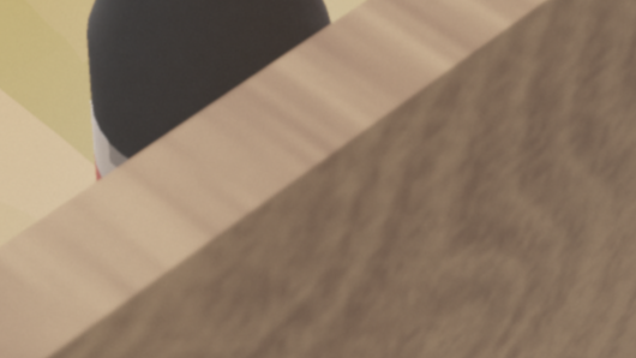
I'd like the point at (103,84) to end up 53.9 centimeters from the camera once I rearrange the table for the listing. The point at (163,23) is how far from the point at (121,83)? 2.1 centimeters.
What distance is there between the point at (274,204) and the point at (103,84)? 20.1 centimeters.
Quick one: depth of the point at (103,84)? 49.7 centimeters.
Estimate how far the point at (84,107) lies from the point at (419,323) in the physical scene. 33.7 centimeters.
